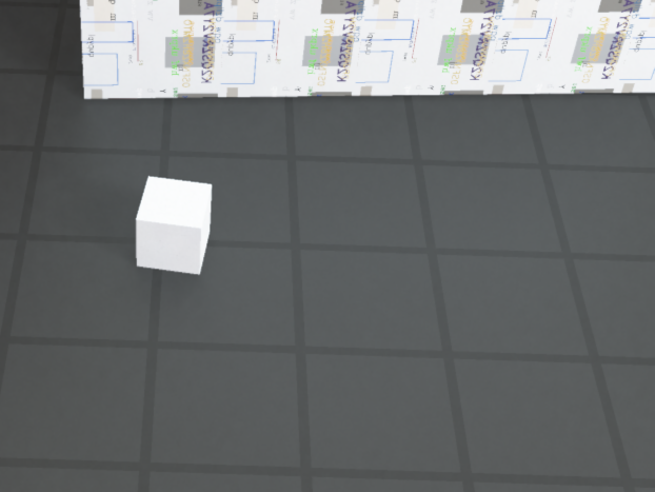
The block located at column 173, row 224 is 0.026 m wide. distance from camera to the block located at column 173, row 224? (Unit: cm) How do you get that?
Real size ≈ 2.6 cm (given)
Edges: (136, 220), (209, 230)
Size in pixels = sqrt((209 - 136)^2 + (230 - 220)^2) = 74 px
Focal length ≈ 1270 px
Distance = focal length * real size / size in pixels = 1270 * 2.6 / 74 = 44.6 cm
